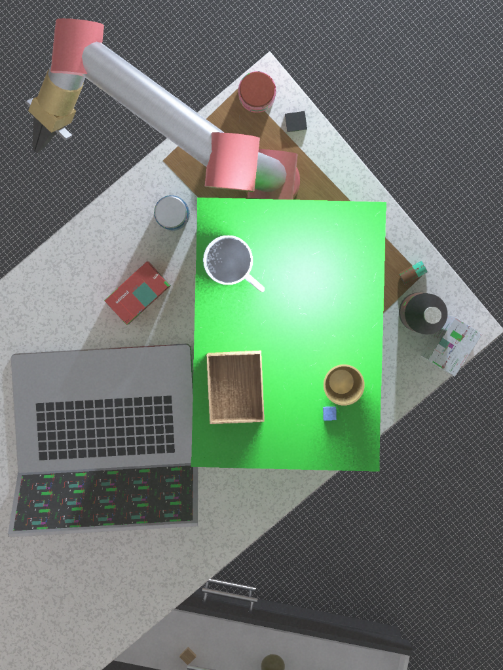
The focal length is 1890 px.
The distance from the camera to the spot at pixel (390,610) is 450 centimetres.
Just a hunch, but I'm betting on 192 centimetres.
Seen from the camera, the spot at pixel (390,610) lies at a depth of 450 centimetres.
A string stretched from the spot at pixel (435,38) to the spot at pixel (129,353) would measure 127 centimetres.
